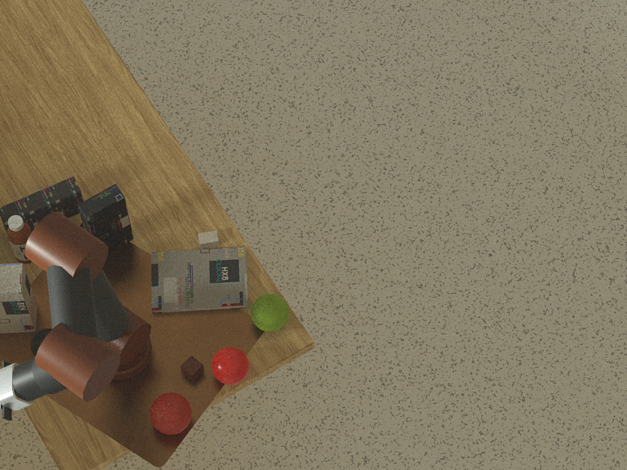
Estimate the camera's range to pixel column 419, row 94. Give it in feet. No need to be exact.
The range from the camera to pixel column 419, row 94 is 14 ft.
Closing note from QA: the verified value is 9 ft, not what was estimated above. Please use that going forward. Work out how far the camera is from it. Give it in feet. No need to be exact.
Measured from the camera, pixel column 419, row 94 is 9 ft away.
